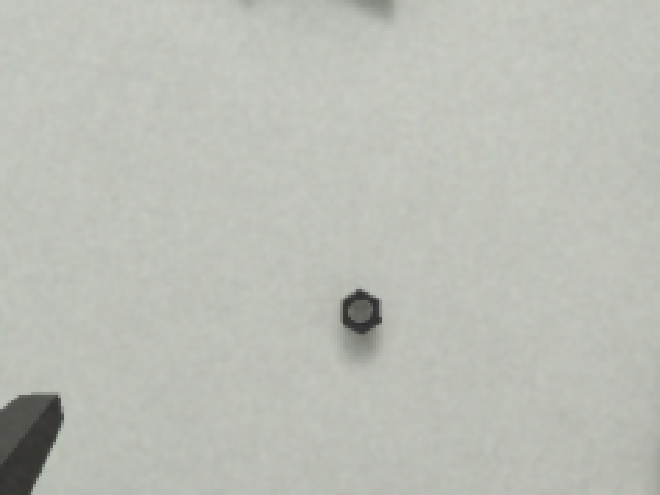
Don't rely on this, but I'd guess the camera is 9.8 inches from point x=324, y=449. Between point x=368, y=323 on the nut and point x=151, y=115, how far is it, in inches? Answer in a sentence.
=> Point x=368, y=323 on the nut and point x=151, y=115 are 3.9 inches apart.
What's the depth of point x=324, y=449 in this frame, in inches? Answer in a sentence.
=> The z-distance from the camera to point x=324, y=449 is 9.7 inches.
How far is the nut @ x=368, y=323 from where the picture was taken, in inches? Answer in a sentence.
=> The camera sees the nut @ x=368, y=323 at a depth of 9.3 inches.
